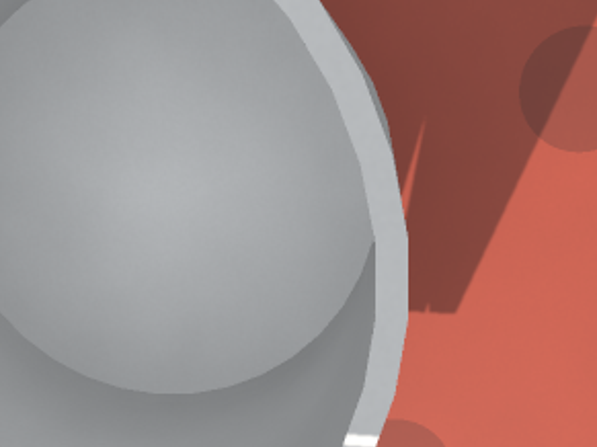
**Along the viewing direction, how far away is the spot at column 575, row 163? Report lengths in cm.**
16.6 cm.

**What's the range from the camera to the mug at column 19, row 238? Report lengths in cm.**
Looks like 17.4 cm.

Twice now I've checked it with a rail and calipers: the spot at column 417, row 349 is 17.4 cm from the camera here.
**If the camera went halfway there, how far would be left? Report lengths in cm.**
That would be 8.7 cm.

